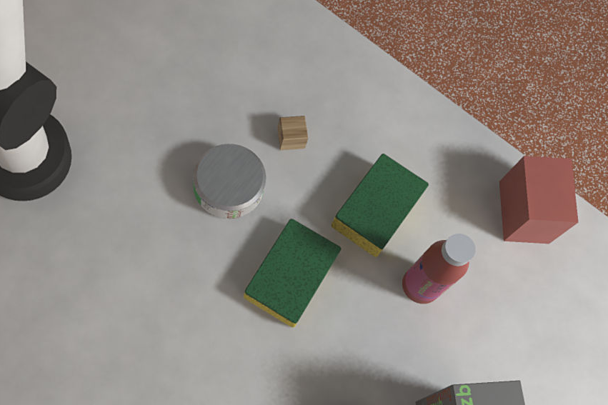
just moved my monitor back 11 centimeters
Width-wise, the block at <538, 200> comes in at 8.4 centimeters.
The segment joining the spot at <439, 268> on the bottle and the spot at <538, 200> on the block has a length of 16.1 centimeters.
